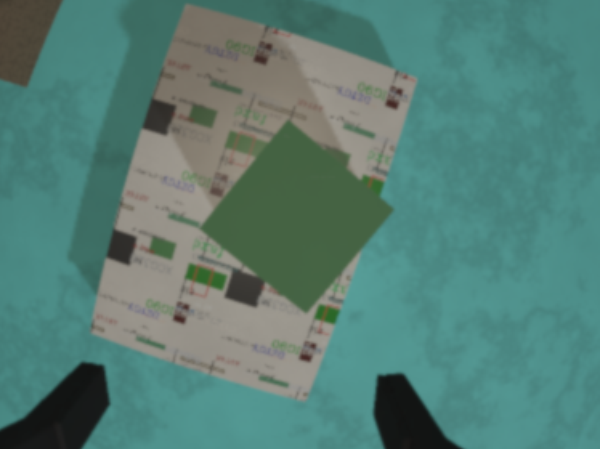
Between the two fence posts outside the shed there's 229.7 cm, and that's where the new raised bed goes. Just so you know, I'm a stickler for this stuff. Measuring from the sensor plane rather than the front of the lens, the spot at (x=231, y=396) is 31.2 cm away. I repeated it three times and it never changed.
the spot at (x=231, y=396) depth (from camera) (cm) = 31.2
